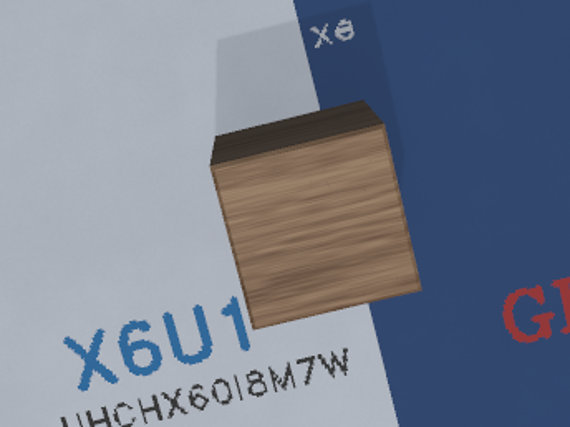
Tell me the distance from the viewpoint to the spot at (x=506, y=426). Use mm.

321

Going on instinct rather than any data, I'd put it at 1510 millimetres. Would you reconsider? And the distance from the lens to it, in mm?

321

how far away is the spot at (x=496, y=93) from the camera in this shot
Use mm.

293

